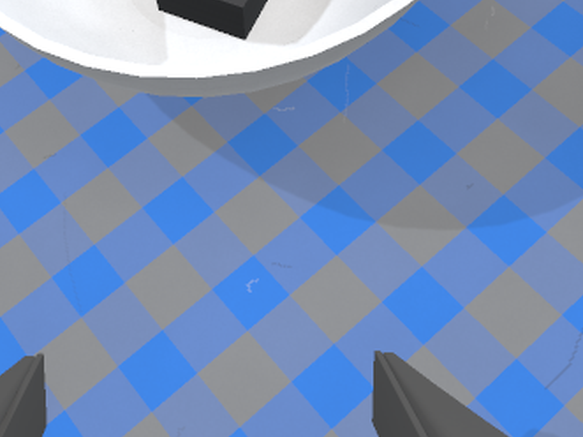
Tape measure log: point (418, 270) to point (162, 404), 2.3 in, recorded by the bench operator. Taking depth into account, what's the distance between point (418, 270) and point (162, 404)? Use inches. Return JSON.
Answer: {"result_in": 2.3}
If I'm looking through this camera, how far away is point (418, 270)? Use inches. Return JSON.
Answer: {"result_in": 6.3}
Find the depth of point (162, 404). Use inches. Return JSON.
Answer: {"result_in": 5.8}
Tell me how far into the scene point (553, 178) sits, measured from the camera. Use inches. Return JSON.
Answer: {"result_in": 6.6}
